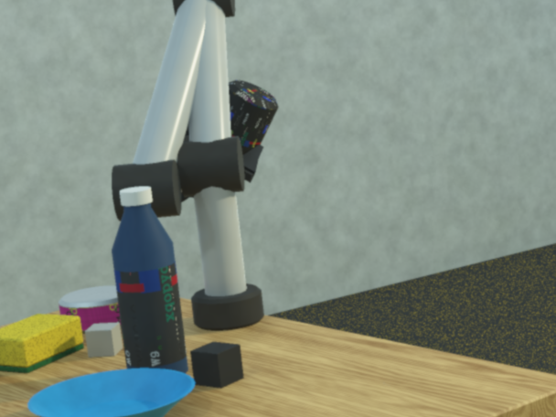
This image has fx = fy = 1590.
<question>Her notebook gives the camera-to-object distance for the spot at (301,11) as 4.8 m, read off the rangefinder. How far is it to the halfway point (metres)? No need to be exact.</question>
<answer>2.4 m</answer>
